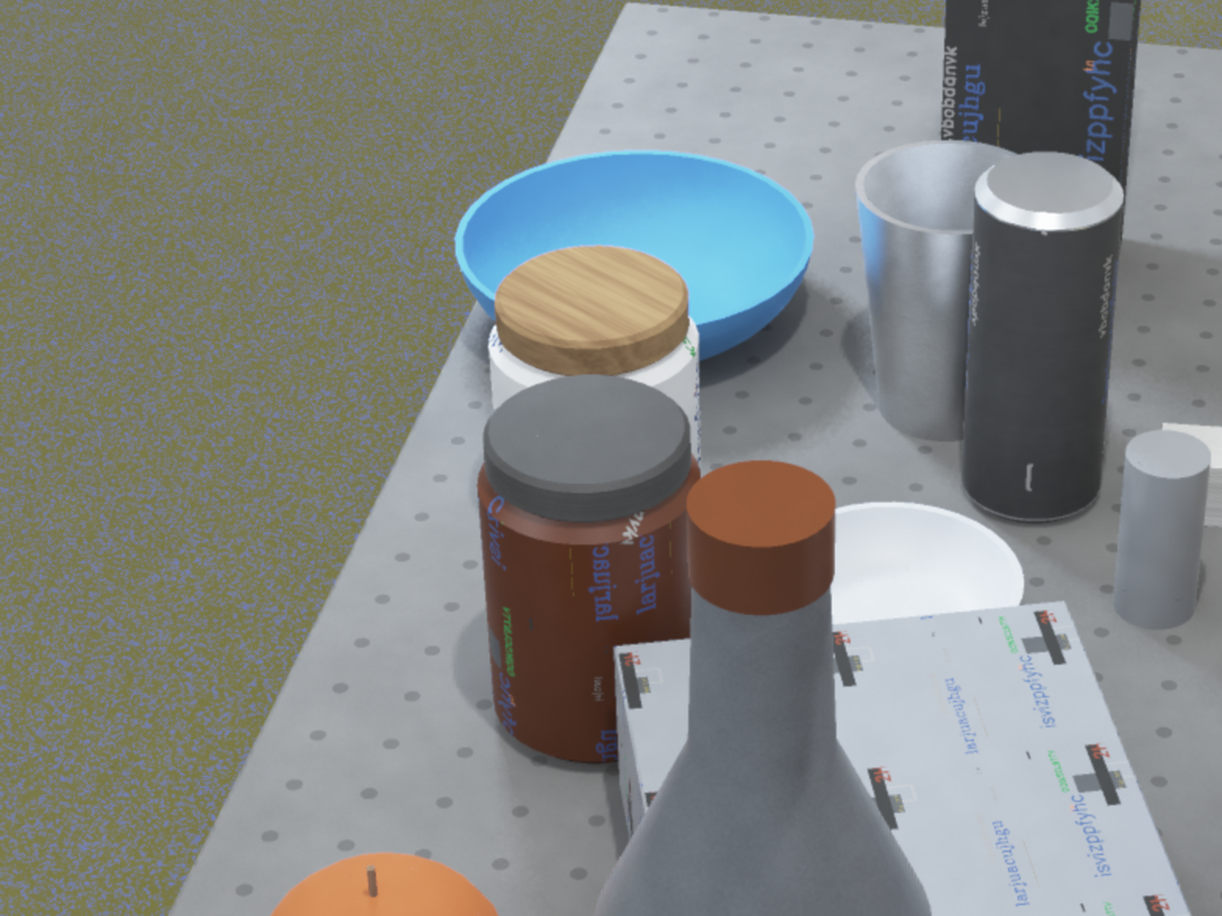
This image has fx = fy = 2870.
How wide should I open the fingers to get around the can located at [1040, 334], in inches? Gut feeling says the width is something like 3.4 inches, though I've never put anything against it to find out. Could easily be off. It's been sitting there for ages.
2.1 inches
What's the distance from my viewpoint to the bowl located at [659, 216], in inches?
48.6 inches
